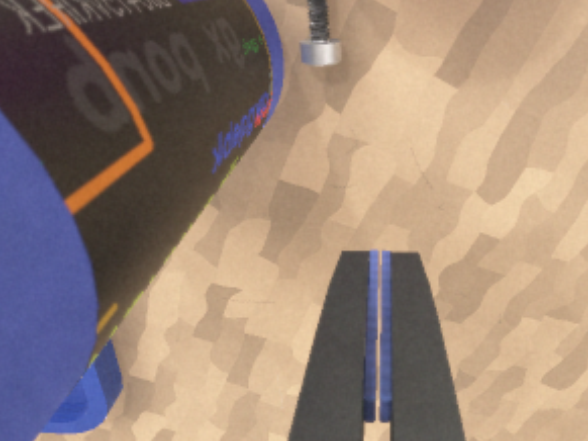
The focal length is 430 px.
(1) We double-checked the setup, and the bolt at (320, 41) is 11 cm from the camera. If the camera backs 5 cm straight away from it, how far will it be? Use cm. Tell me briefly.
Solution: It works out to 16 cm.
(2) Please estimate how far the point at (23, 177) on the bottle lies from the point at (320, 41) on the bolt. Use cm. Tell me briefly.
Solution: Straight line: 8.7 cm.
